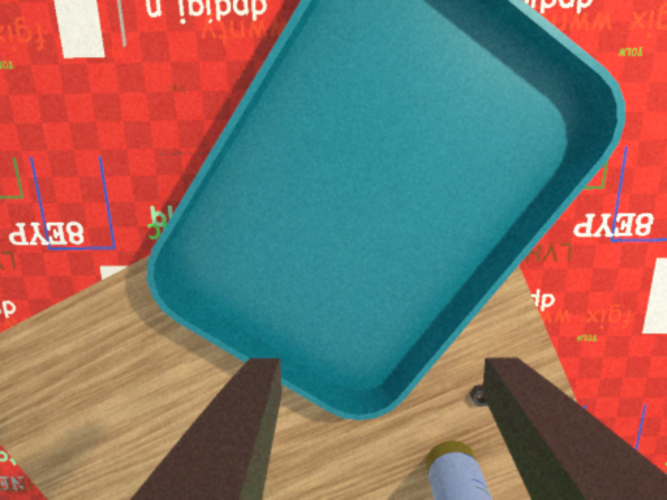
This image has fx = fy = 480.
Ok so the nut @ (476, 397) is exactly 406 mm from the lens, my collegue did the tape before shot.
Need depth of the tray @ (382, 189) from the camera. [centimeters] It's 36cm away.
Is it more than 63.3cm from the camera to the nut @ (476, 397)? No
